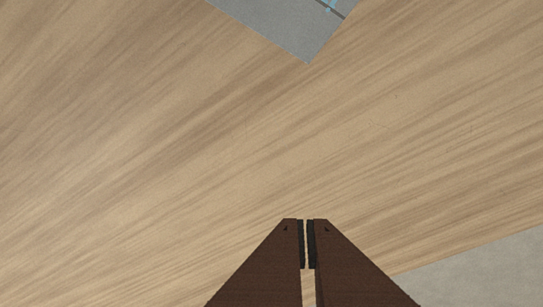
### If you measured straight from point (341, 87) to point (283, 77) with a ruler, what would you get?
0.04 meters

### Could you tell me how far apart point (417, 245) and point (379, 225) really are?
0.05 meters

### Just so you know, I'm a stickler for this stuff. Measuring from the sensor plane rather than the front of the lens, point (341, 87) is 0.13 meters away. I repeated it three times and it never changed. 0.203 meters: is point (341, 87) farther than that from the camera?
no

